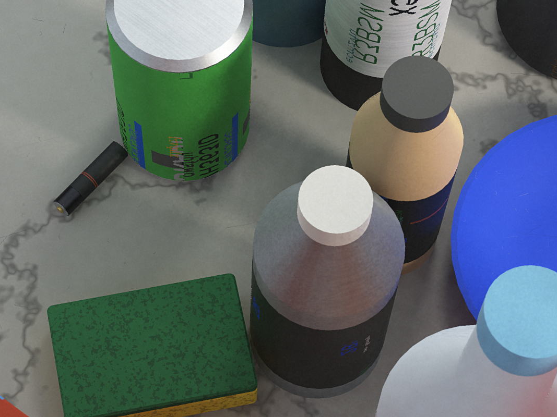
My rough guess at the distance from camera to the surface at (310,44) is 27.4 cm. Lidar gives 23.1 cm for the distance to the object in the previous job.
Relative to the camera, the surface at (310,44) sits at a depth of 90.3 cm.
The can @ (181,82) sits 76.9 cm from the camera.
